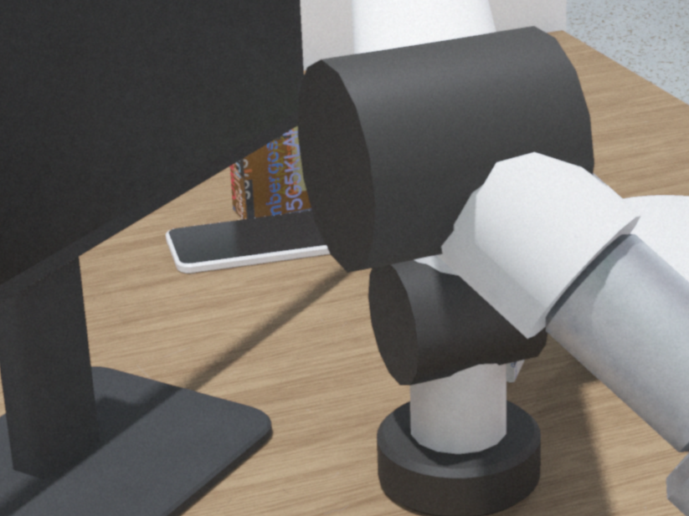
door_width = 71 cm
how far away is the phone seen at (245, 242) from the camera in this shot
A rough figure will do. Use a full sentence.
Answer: The scene depth at the phone seen at (245, 242) is 142 cm.
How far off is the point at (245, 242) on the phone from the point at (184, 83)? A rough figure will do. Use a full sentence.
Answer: Taking depth into account, the point at (245, 242) on the phone and the point at (184, 83) are 31 cm apart.
